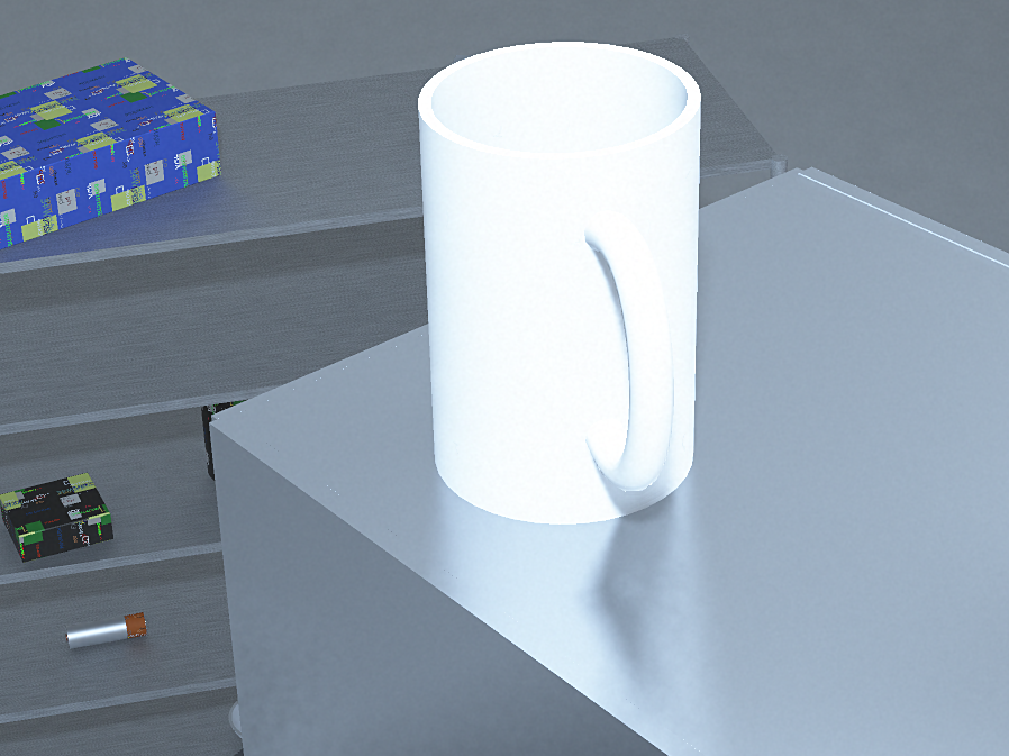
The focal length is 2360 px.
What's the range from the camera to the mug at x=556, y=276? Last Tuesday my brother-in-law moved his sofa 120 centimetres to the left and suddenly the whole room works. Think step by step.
Real size ~ 6.5 cm
Endpoints: (427, 283), (696, 283)
Size in the image = 696 - 427 = 269 px
Distance = focal length * real size / size in the image = 2360 * 6.5 / 269 = 57.0 cm
